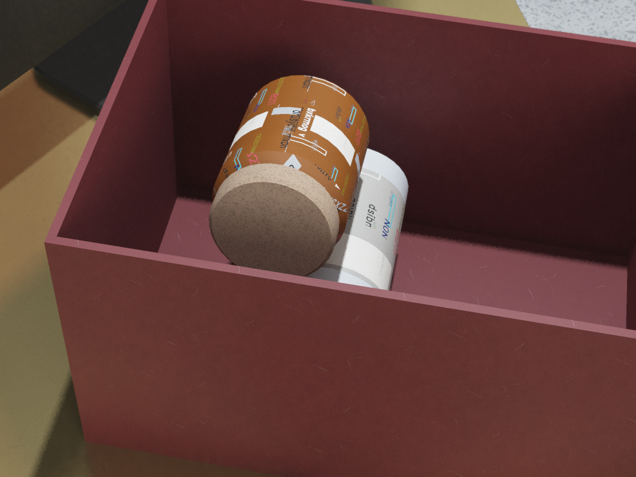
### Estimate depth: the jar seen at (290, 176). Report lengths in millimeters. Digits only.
597

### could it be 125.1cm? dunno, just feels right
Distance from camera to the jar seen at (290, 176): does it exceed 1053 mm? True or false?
false

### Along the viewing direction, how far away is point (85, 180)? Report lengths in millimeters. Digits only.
593

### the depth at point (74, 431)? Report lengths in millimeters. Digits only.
691

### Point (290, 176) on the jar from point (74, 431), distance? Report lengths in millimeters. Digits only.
207

